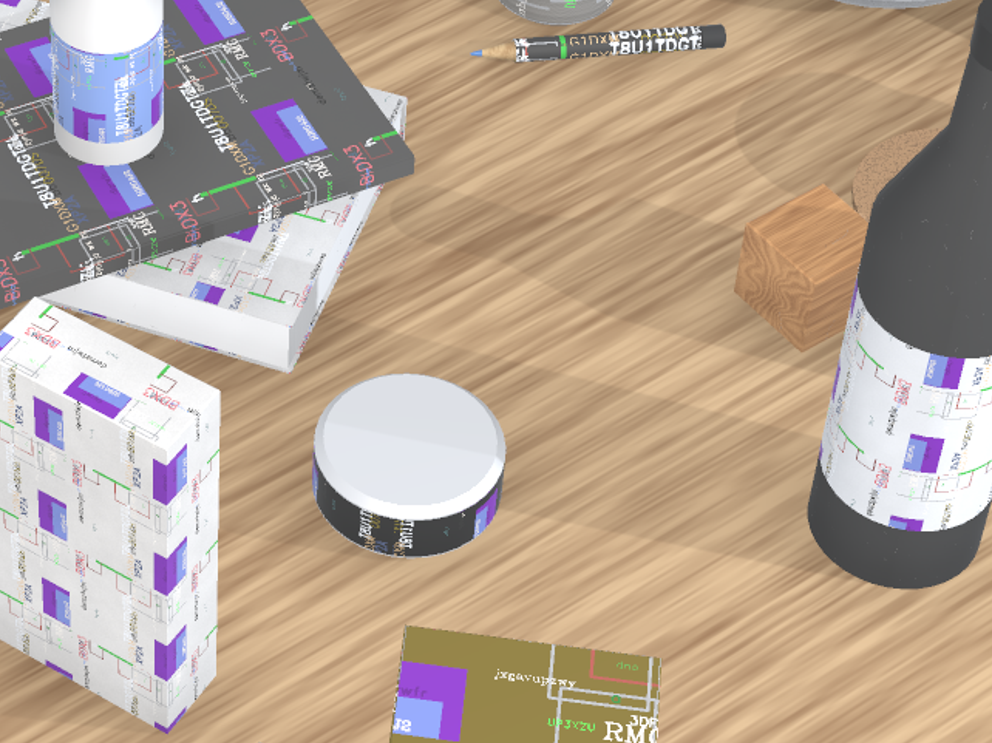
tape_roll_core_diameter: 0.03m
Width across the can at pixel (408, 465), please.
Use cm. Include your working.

Depth ~ 140.5 cm
Endpoints: (312, 465), (504, 465)
Apparent size = 504 - 312 = 192 px
Focal length ~ 3190 px
Physical size = depth * apparent size / focal length = 140.5 * 192 / 3190 = 8.5 cm
